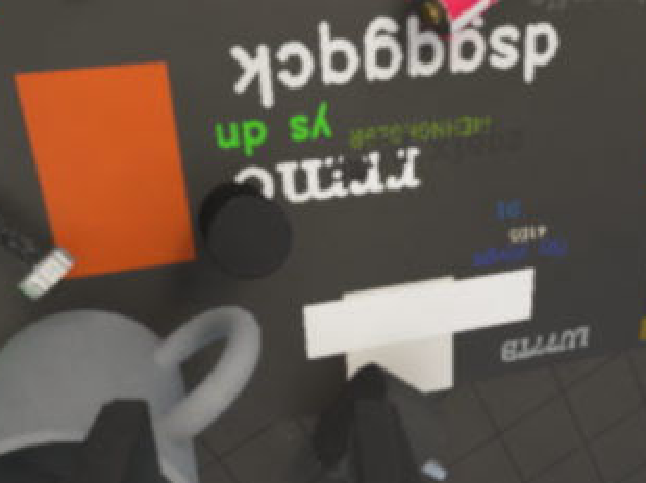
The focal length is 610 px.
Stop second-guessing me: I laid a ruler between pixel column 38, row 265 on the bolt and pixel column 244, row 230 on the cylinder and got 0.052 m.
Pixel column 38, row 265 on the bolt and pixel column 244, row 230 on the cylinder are 0.052 m apart.
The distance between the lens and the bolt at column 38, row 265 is 0.147 m.
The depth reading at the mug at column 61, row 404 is 0.112 m.
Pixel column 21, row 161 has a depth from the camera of 0.151 m.
